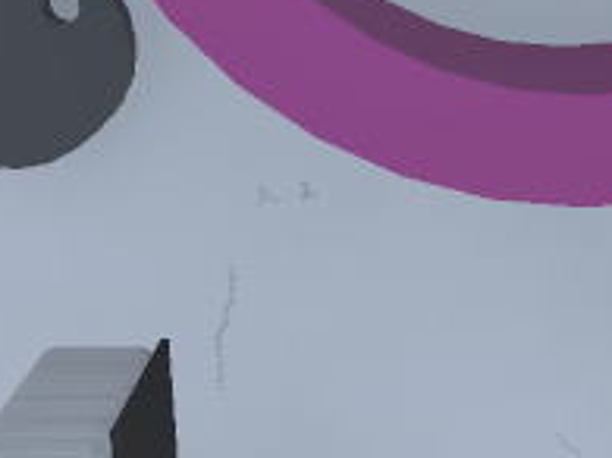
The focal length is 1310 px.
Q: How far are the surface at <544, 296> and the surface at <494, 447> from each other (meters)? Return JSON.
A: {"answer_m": 0.019}
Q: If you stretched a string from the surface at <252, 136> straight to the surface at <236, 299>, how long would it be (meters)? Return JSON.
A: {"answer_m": 0.019}
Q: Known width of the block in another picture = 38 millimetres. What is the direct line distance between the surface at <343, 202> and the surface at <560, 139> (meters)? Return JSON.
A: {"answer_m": 0.035}
